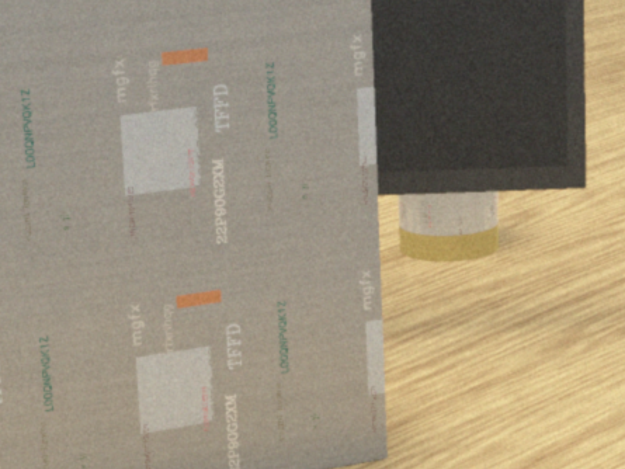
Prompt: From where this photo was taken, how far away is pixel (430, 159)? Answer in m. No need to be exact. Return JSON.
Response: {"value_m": 1.12}

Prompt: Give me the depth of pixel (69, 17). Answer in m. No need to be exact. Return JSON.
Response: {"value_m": 0.89}

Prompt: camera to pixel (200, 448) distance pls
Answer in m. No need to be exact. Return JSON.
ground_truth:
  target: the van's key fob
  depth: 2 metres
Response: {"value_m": 0.95}

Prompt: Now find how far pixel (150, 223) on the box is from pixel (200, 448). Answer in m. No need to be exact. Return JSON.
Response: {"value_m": 0.1}

